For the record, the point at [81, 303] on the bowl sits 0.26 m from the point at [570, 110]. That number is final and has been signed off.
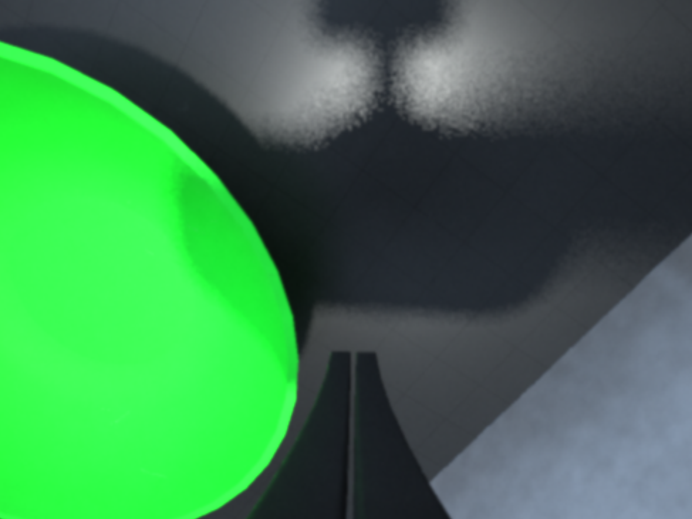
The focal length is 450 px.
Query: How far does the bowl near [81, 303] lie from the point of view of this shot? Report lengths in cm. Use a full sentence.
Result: The range from the camera to the bowl near [81, 303] is 24.9 centimetres.
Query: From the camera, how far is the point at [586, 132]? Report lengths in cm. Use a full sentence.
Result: Seen from the camera, the point at [586, 132] lies at a depth of 19.9 centimetres.
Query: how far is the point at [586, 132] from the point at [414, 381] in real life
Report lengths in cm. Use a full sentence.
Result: The point at [414, 381] and the point at [586, 132] are 15.3 centimetres apart.
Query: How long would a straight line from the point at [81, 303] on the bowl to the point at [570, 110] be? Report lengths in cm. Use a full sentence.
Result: As the crow flies, the point at [81, 303] on the bowl to the point at [570, 110] is 26 centimetres.
